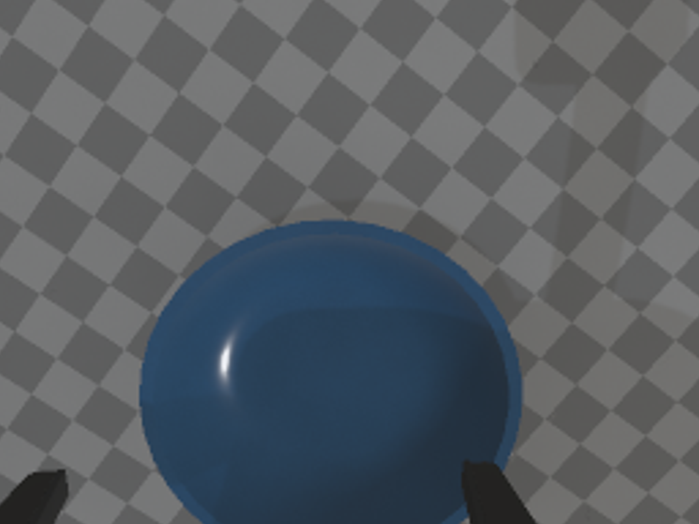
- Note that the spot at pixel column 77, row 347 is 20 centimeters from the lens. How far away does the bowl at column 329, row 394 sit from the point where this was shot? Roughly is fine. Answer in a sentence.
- Relative to the camera, the bowl at column 329, row 394 sits at a depth of 20 centimeters.
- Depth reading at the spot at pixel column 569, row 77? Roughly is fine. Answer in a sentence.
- The spot at pixel column 569, row 77 is at a depth of 18 centimeters.
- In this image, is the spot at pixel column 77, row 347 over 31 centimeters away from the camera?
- no
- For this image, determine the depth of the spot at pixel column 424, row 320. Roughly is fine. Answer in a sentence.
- The spot at pixel column 424, row 320 sits 19 centimeters from the camera.
